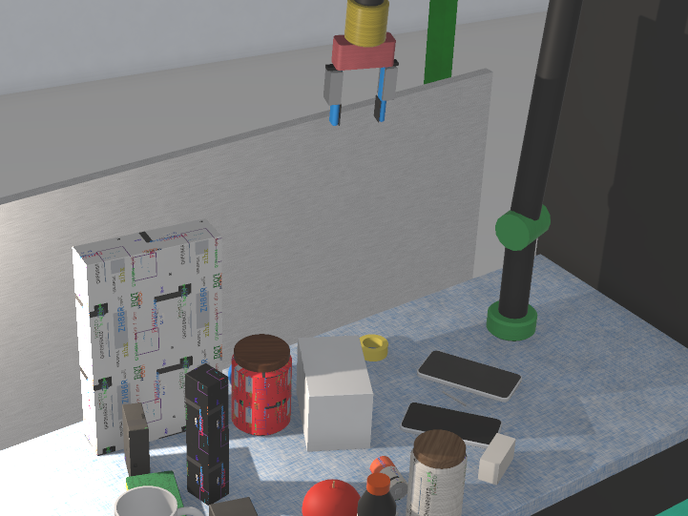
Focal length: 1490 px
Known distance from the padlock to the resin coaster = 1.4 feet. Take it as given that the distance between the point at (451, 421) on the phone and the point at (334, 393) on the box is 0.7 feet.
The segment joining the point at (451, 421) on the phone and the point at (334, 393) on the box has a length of 0.7 feet.
